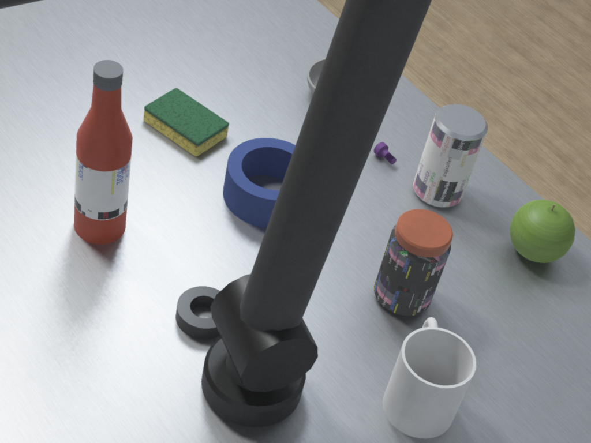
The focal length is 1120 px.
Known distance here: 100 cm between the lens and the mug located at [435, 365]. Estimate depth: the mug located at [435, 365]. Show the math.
Depth = 100.0 cm, as given
There's nothing to calculate: the depth is 100.0 cm.
